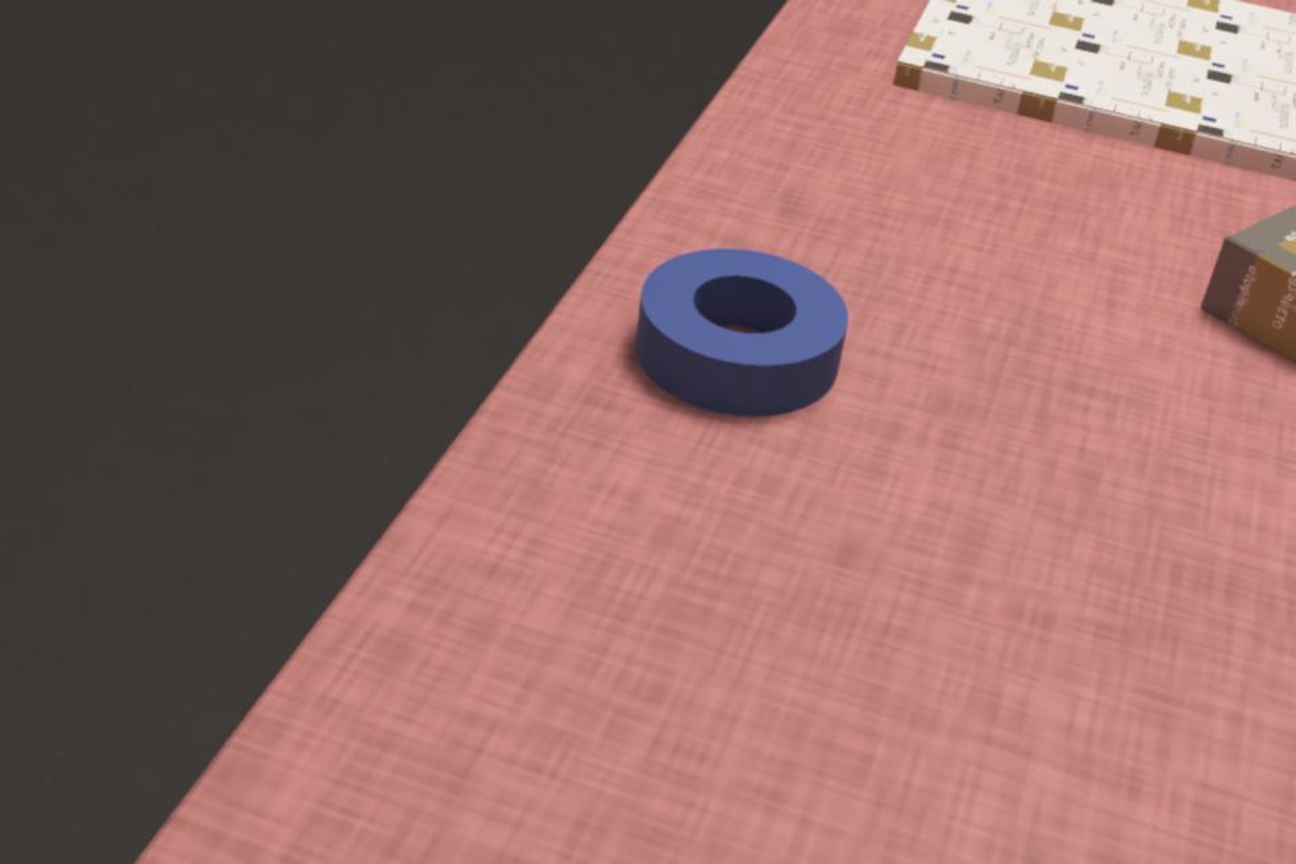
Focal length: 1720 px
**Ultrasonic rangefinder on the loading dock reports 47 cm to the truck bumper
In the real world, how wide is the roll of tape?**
6.2 cm wide.

